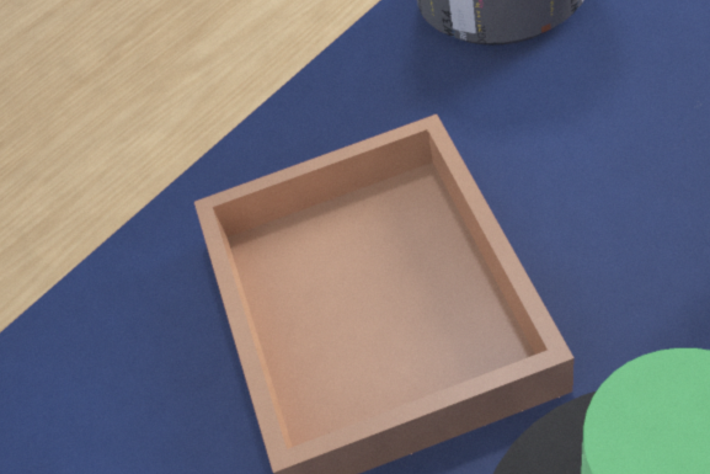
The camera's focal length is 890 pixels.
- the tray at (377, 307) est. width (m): 0.1
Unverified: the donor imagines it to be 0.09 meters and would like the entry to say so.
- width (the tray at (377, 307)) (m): 0.1
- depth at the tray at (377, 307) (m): 0.31
